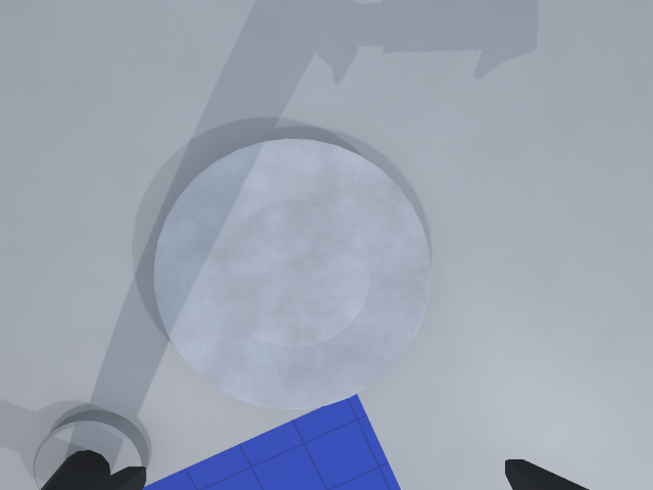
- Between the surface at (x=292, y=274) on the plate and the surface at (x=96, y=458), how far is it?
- around 8.8 in
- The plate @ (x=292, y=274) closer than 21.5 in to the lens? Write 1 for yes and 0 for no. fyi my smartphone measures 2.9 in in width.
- 1
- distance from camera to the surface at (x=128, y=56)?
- around 13.1 in
